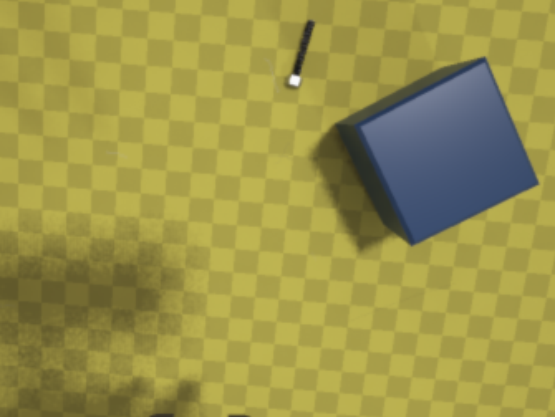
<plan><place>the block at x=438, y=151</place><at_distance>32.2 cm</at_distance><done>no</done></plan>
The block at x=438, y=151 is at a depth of 17.2 cm.
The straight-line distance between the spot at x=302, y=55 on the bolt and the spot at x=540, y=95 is 8.3 cm.
